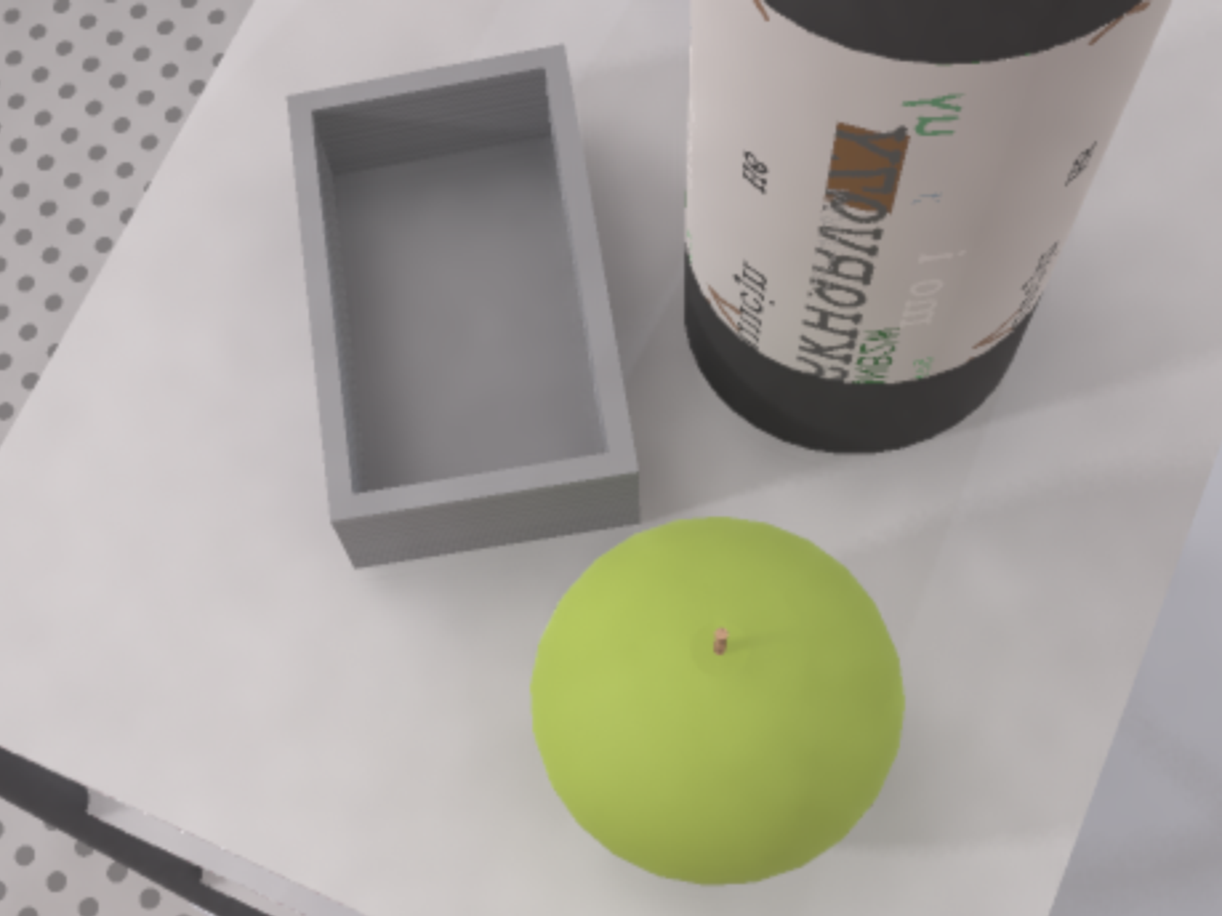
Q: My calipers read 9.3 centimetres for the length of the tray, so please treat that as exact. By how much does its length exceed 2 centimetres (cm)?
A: That would be 7.3 centimetres.
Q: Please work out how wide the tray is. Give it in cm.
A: 5.3 centimetres
